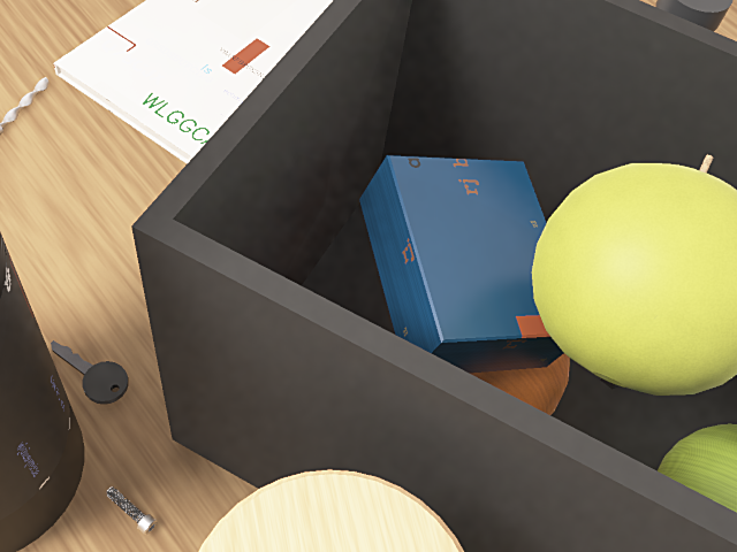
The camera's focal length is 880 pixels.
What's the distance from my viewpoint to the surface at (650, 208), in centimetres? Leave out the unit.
27.1

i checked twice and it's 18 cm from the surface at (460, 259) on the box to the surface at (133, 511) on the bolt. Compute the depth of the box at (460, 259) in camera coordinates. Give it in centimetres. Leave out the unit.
32.4

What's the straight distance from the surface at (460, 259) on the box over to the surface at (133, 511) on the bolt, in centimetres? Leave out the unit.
18

